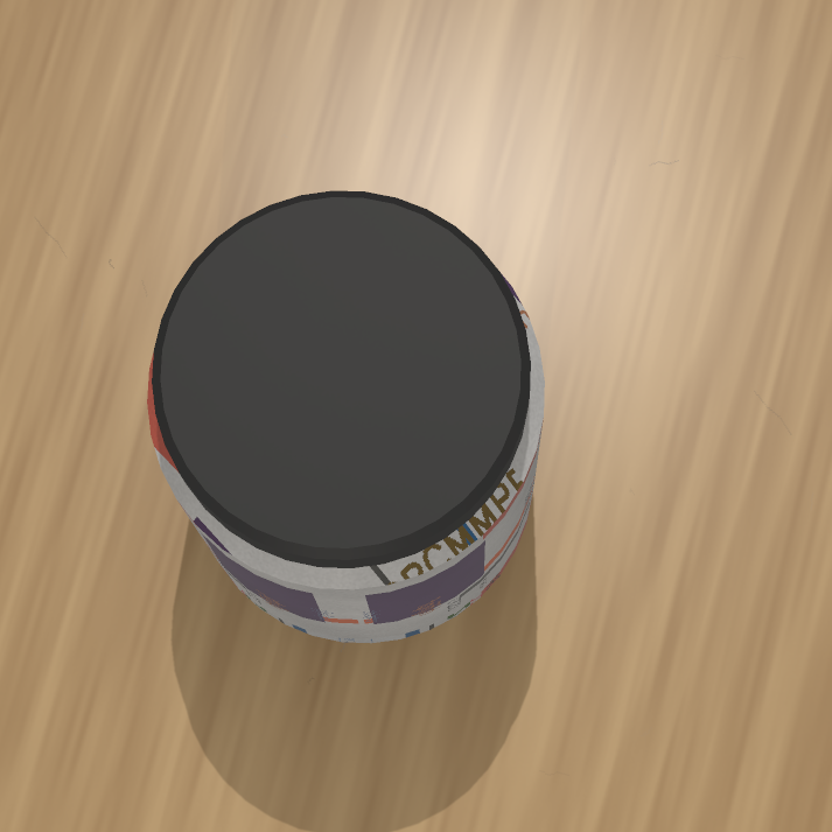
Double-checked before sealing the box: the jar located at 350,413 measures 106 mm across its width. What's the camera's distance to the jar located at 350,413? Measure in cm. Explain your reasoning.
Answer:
Actual size ~ 10.6 cm, as given
Endpoints: (192, 522), (521, 302)
Size in pixels = sqrt((521 - 192)**2 + (522 - 302)**2) = 396 px
Focal length ~ 2400 px
Distance from the camera = focal length * actual size / size in pixels = 2400 * 10.6 / 396 = 64.2 cm
